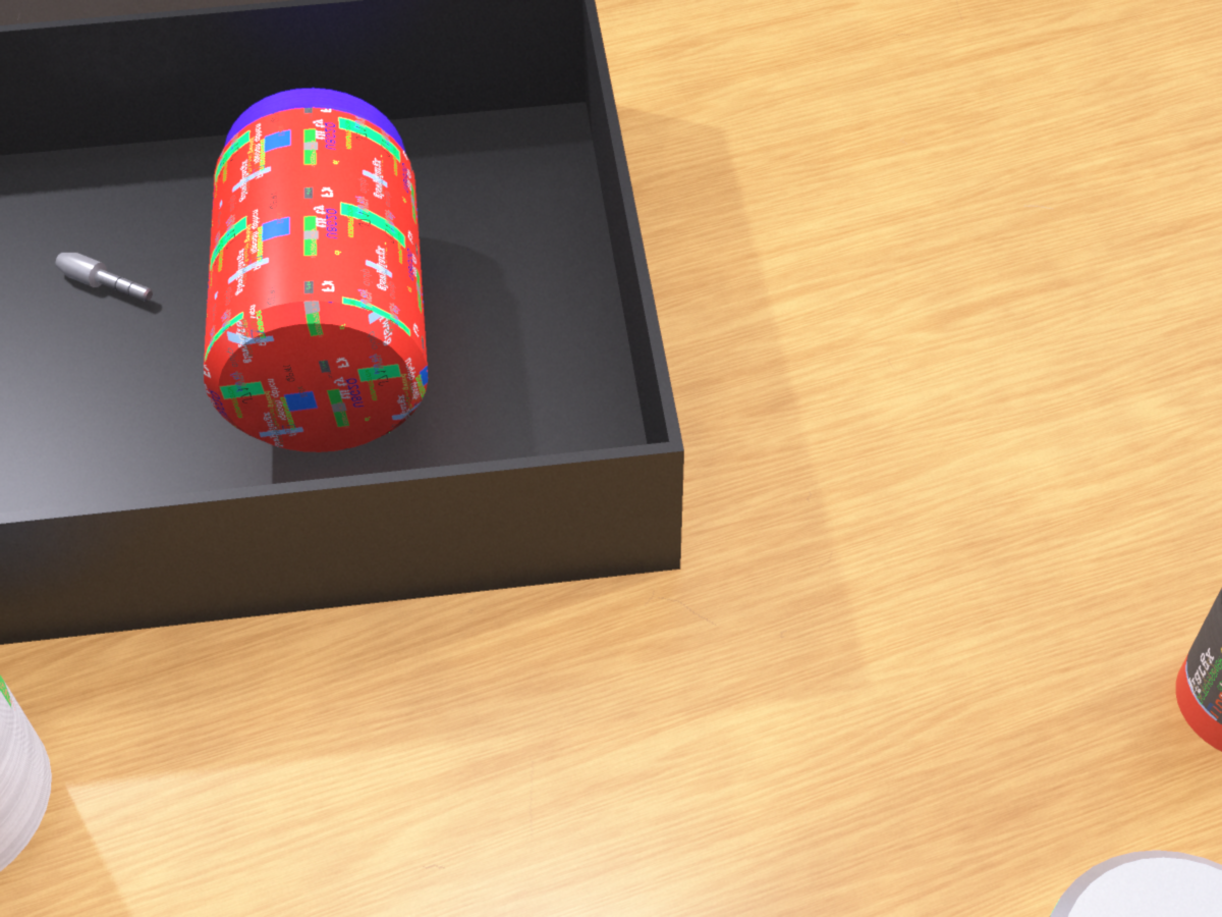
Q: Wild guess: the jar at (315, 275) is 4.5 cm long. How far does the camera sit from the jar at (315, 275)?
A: 60 cm
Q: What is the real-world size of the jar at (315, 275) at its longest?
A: 16 cm
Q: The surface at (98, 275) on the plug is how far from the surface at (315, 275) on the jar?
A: 16.9 cm
